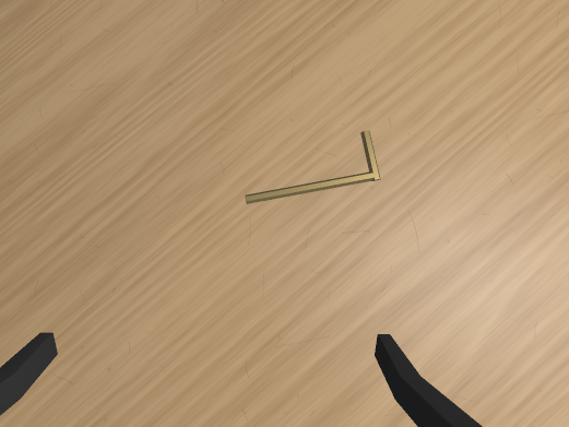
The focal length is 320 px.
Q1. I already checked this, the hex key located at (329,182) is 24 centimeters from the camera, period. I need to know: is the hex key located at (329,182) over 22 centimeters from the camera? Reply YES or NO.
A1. YES.

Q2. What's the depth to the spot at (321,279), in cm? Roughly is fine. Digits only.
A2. 24

